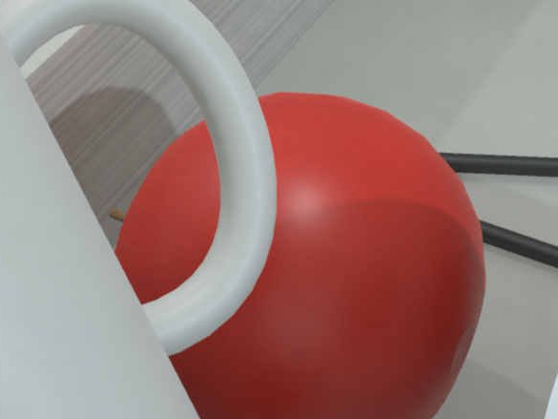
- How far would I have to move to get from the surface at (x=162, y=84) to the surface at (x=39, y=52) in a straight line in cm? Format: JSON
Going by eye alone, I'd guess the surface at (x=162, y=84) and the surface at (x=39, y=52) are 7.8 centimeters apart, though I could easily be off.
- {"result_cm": 5.6}
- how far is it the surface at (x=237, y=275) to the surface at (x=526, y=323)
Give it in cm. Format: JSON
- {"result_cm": 12.9}
